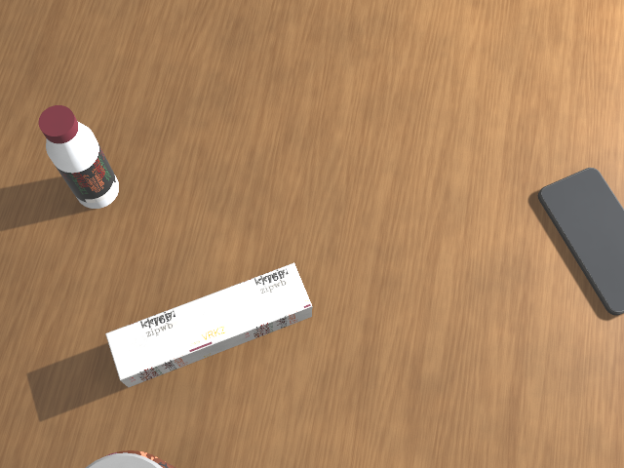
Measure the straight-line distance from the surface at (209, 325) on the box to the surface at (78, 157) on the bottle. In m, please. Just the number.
0.186
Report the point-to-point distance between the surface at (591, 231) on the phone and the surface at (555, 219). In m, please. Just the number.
0.036
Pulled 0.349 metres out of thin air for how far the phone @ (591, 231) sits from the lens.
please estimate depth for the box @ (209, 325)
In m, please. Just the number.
0.701
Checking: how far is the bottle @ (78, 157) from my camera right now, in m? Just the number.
0.687
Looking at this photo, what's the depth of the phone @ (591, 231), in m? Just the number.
0.766
